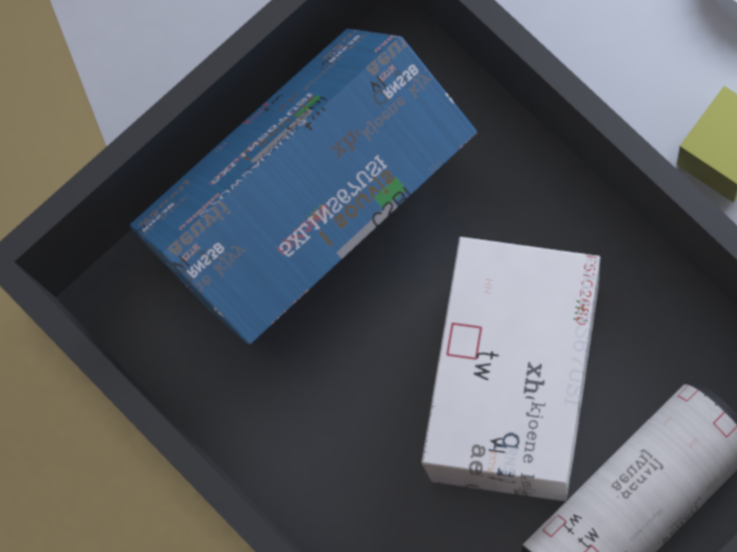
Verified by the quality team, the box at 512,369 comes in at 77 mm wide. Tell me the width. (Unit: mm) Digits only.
77

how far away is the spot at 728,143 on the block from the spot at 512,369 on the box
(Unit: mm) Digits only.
188

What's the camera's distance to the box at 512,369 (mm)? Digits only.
863

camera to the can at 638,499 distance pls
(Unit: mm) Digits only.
859

